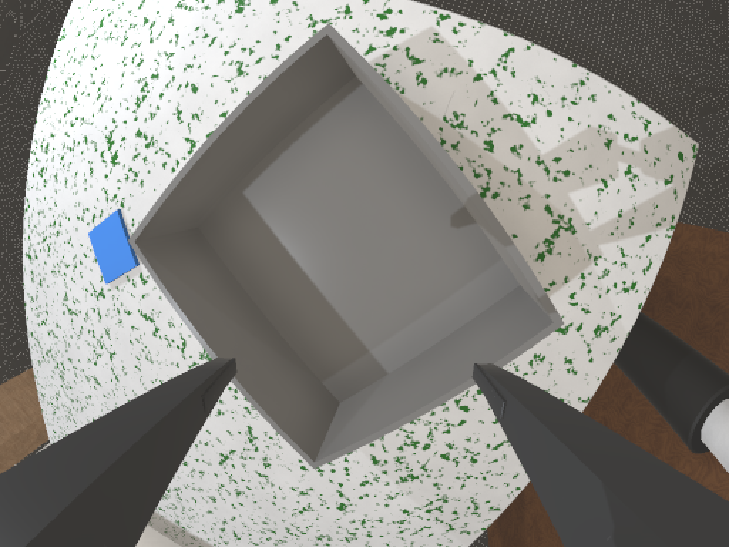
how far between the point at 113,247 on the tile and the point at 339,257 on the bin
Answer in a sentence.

The vector from the point at 113,247 on the tile to the point at 339,257 on the bin has a length of 240 mm.

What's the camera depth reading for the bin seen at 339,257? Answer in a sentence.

The depth of the bin seen at 339,257 is 264 mm.

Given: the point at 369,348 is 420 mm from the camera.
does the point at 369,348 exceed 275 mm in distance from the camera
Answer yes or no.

Yes

